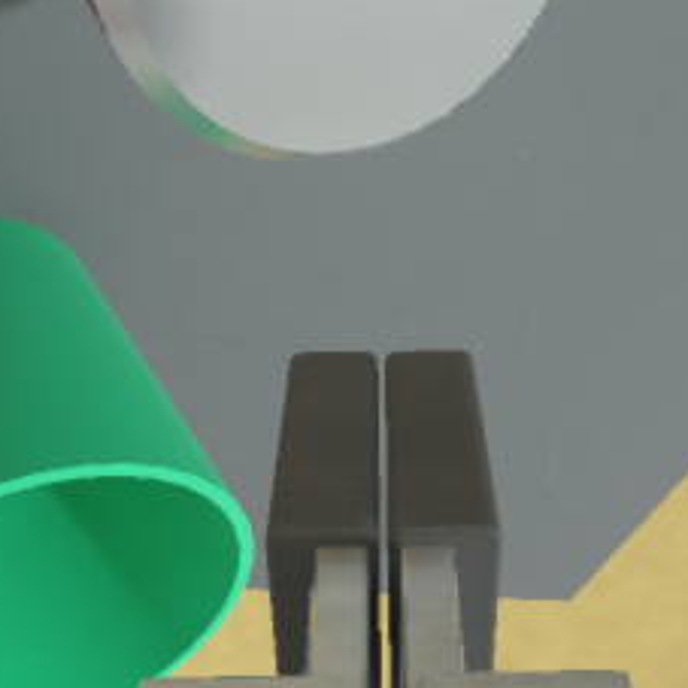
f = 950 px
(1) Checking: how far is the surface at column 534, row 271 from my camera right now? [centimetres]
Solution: 36.3
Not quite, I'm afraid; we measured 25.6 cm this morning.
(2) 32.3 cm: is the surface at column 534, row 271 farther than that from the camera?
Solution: No.
